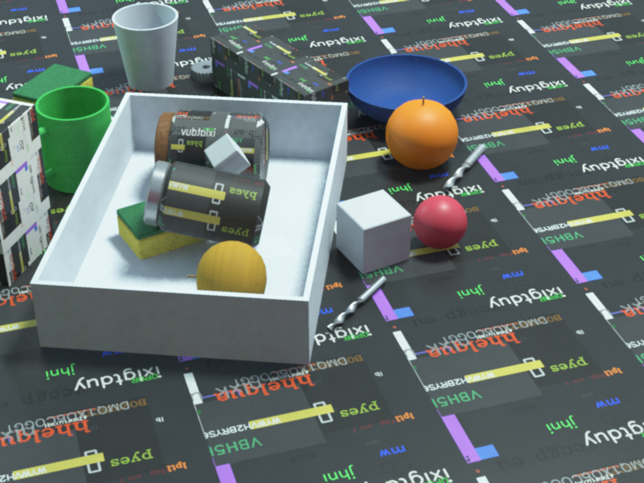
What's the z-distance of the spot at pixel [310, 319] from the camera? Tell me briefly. Estimated at 1185 millimetres.
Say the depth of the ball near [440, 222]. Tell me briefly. Close to 1321 millimetres.
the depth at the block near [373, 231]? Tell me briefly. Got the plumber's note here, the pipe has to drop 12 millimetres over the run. Looks like 1296 millimetres.
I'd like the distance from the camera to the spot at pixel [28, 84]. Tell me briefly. It's 1592 millimetres away.
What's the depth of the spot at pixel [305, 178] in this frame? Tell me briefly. The spot at pixel [305, 178] sits about 1471 millimetres away.
